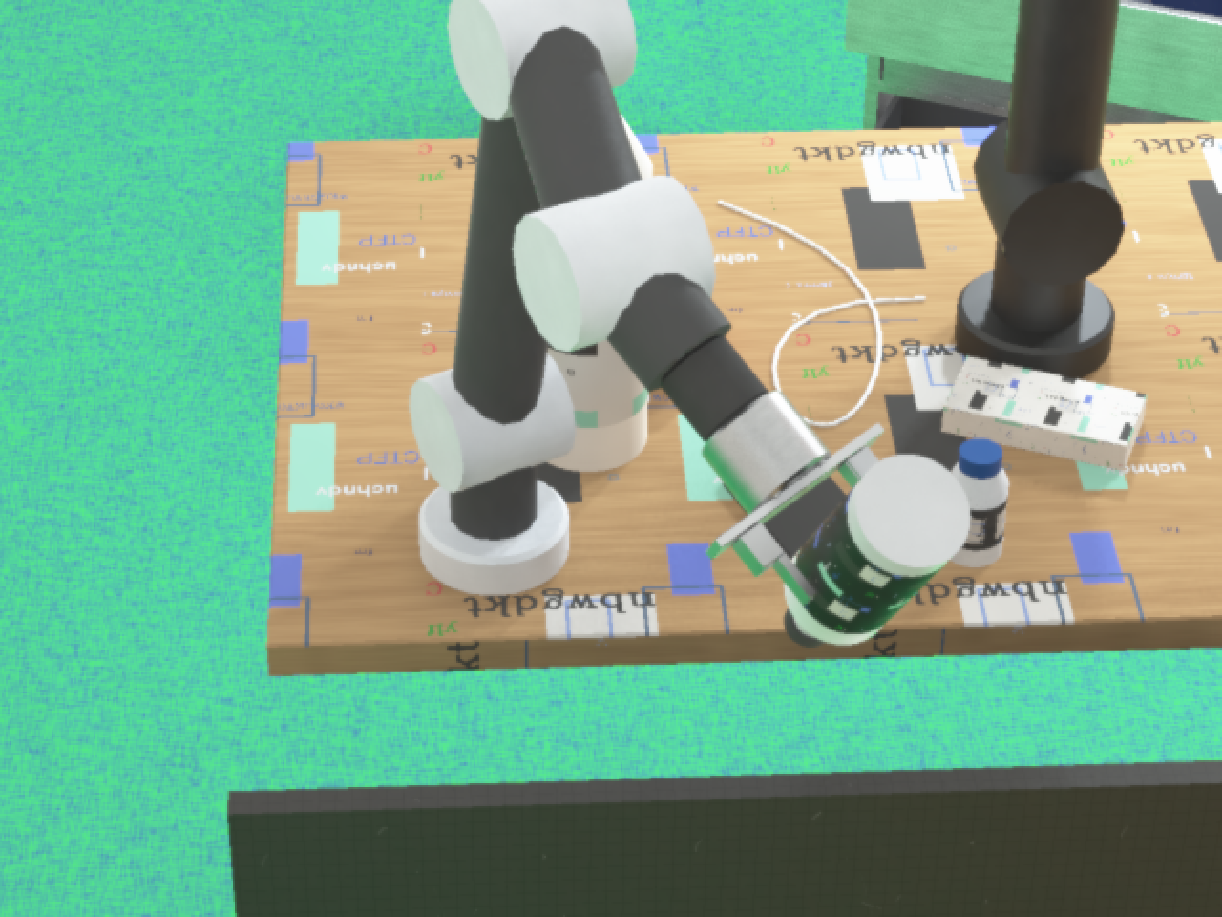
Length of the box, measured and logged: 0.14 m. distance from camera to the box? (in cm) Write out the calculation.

Physical span ≈ 14.0 cm (your figure)
Edges: (952, 393), (1137, 433)
Span in pixels = √((1137 - 952)² + (433 - 393)²) = 189 px
Focal length ≈ 3260 px
Depth = focal length × physical span / span in pixels = 3260 × 14.0 / 189 = 241.5 cm
